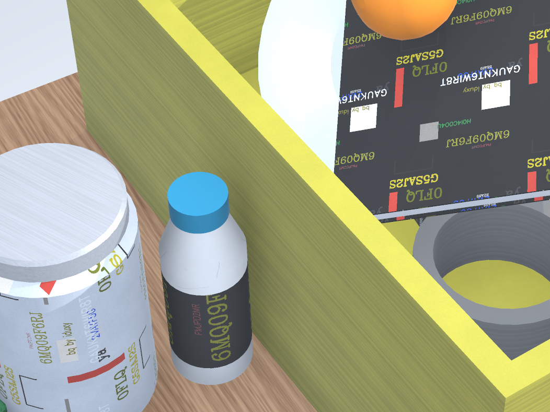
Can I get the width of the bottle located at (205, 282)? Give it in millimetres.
Looks like 44 mm.
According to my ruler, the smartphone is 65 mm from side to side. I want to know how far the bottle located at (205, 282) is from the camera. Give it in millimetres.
The depth is 792 mm.
